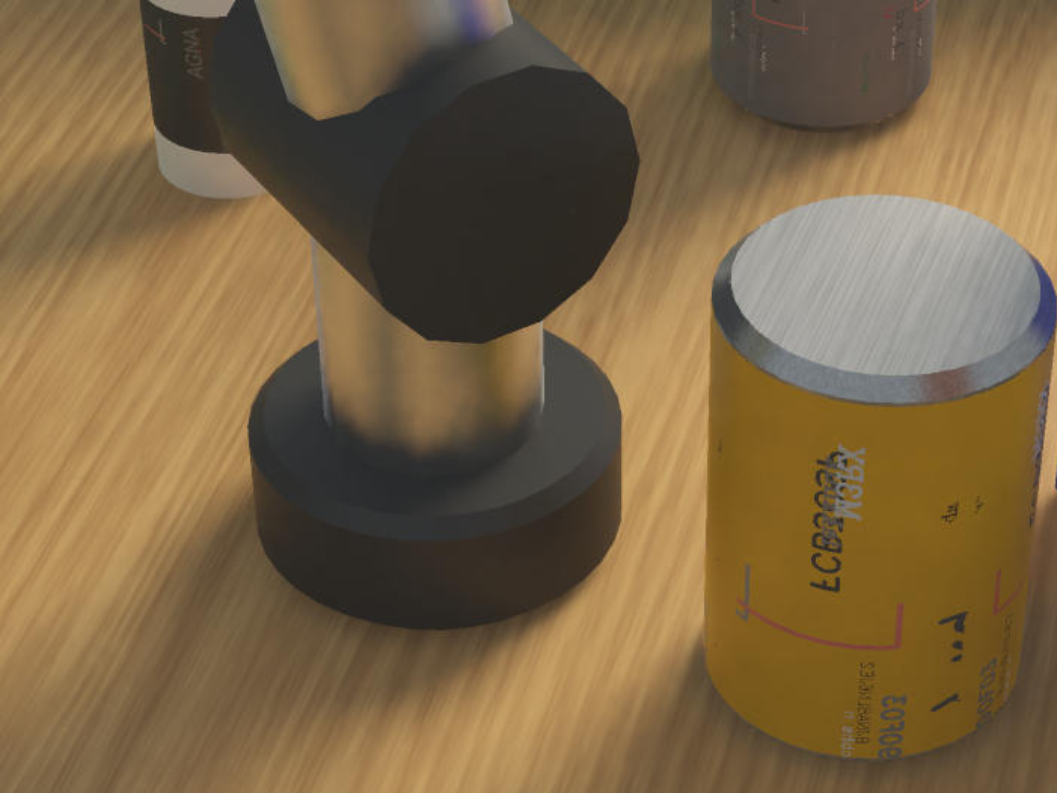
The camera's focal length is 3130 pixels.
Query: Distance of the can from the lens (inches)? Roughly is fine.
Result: Roughly 26 inches.
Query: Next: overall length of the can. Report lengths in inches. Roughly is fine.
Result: close to 5 inches
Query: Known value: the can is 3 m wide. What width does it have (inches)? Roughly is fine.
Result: Roughly 3 inches. The 3 m figure must have the wrong number or unit.
